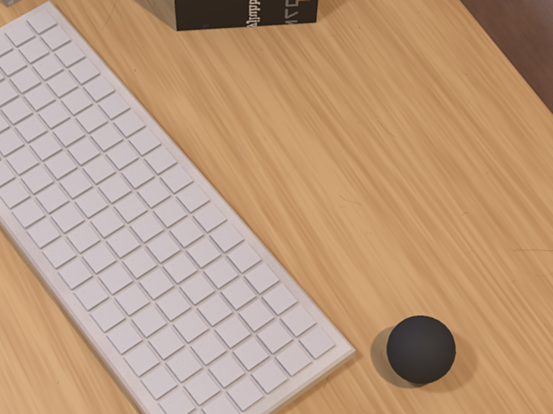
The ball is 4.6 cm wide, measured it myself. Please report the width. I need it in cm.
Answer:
It's 4.6 cm, as stated.
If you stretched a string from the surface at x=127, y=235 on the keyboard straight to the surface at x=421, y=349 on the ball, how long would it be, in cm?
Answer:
22.9 cm
